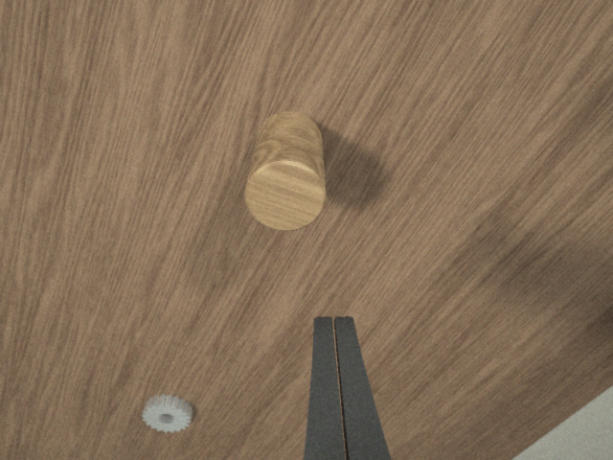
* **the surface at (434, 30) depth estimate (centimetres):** 25.7
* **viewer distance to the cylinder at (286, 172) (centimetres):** 22.7
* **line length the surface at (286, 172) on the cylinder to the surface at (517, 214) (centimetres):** 18.8
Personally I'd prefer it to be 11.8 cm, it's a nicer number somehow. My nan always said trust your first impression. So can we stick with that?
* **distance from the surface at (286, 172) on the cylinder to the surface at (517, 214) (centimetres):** 18.8
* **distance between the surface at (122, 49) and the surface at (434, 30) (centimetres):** 17.7
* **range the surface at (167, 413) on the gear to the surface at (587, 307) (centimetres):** 38.6
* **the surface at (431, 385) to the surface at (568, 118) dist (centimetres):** 26.6
